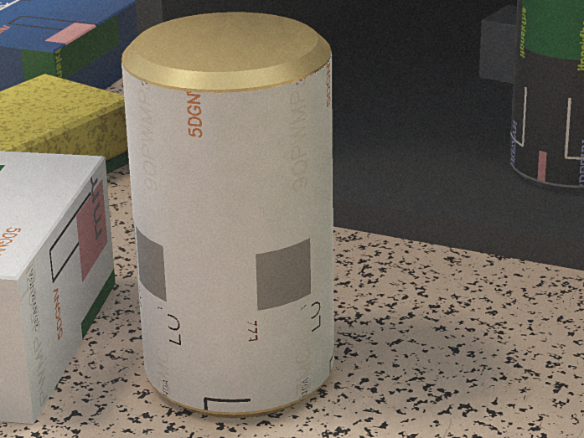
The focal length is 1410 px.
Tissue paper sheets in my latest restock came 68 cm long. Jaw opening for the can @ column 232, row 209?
~6.4 cm.
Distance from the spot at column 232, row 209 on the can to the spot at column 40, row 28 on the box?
~32.8 cm.
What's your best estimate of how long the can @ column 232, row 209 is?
~13.3 cm.
